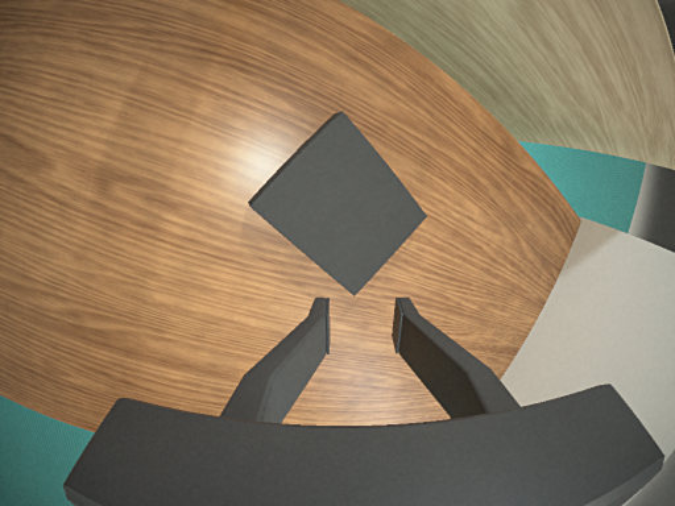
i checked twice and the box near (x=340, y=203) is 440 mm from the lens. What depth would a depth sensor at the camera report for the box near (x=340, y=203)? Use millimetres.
440 mm.

